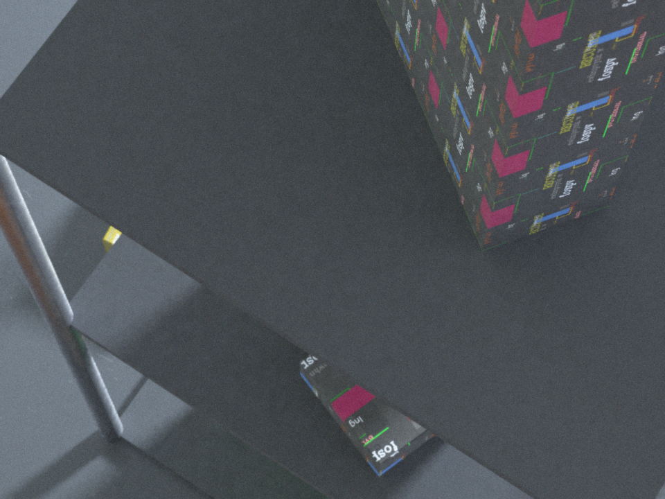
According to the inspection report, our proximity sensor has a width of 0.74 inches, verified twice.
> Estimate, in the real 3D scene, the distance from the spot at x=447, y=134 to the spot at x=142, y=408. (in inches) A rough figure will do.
23 inches
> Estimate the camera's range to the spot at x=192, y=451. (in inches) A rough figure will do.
50 inches
